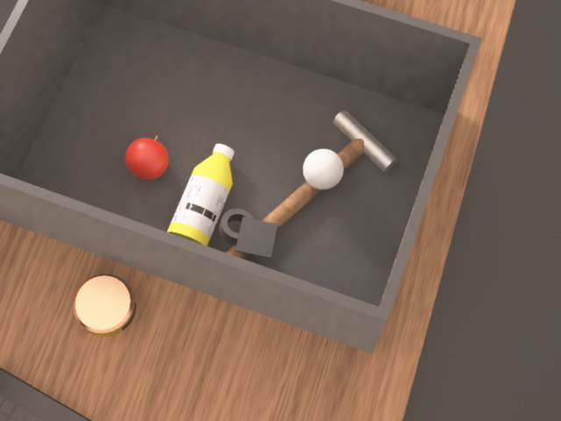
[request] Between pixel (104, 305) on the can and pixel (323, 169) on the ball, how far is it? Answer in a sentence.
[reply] From pixel (323, 169) on the ball to pixel (104, 305) on the can it is 0.36 metres.
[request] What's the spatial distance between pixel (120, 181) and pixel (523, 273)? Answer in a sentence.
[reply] The 3D distance between pixel (120, 181) and pixel (523, 273) comes to 1.01 metres.
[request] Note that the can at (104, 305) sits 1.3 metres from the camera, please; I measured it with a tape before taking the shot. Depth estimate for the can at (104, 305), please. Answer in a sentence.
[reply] Seen from the camera, the can at (104, 305) lies at a depth of 1.3 metres.
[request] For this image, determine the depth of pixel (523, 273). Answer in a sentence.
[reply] In camera coordinates, pixel (523, 273) has a depth of 2.03 metres.
